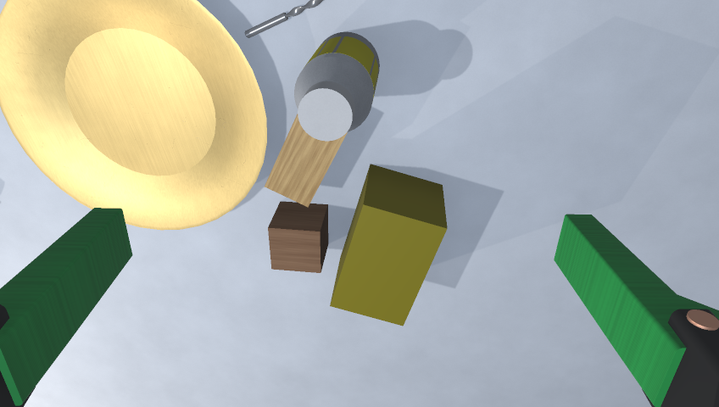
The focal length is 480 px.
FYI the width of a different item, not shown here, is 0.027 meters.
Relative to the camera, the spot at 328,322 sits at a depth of 0.48 meters.
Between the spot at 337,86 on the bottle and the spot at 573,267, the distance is 0.177 meters.
